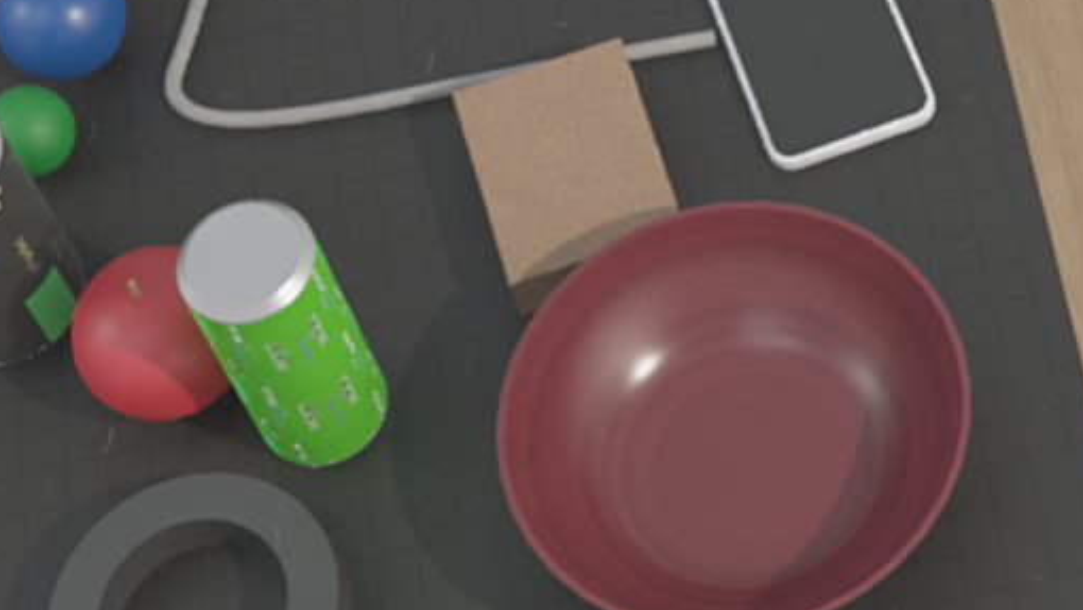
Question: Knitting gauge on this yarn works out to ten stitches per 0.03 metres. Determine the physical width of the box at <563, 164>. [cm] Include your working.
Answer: Depth: about 138.2 cm
Opposite edges: (487, 204), (656, 148)
Size in the image = sqrt((656 - 487)^2 + (204 - 148)^2) = 178 px
Focal length: about 3300 px
Real size = depth * size in the image / focal length = 138.2 * 178 / 3300 = 7.5 cm
